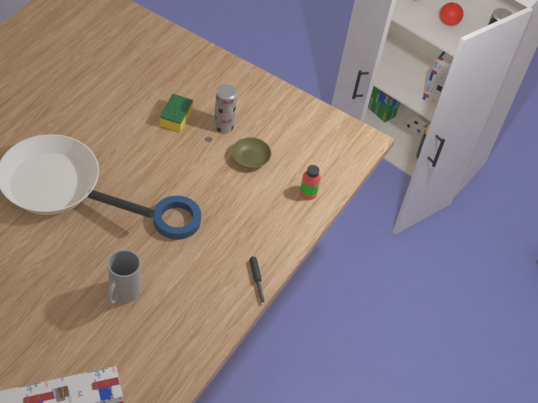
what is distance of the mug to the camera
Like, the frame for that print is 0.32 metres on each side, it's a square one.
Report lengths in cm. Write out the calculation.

Actual size ≈ 6.7 cm
Opposite edges: (109, 277), (140, 277)
Apparent size = 140 - 109 = 31 px
Focal length ≈ 930 px
Distance = focal length * actual size / apparent size = 930 * 6.7 / 31 = 201.0 cm
